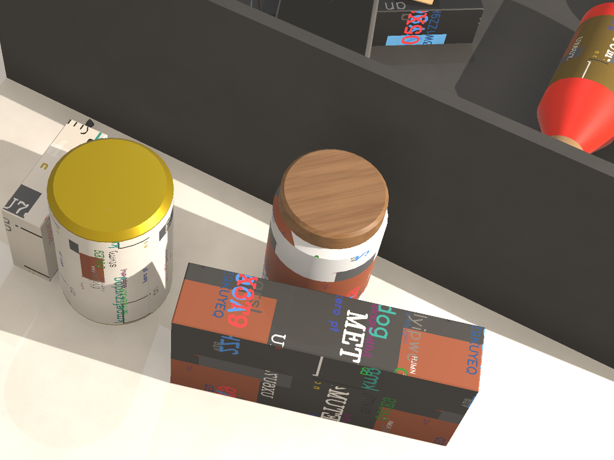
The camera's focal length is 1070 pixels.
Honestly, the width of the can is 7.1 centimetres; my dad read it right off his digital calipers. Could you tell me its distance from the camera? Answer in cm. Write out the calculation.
Actual size = 7.1 cm, as given
Endpoints: (52, 231), (173, 231)
Size in the image = 173 - 52 = 121 px
Distance = focal length × actual size / size in the image = 1070 × 7.1 / 121 = 62.8 cm
